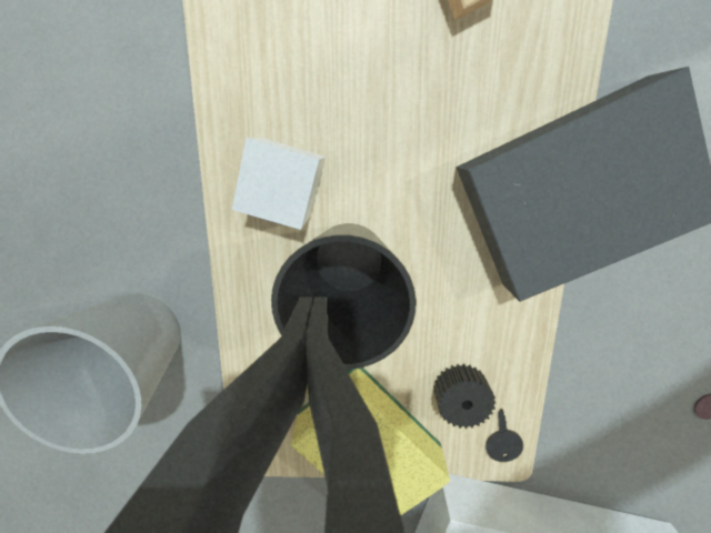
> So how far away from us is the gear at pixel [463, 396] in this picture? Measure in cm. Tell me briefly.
It's about 26.7 cm away.
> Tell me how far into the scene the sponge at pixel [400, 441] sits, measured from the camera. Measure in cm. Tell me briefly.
Depth: 26 cm.
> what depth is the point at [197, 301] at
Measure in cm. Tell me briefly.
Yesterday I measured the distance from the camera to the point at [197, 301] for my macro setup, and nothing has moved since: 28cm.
It's 28 cm away.
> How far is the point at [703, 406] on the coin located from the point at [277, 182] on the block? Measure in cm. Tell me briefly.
34.1 cm
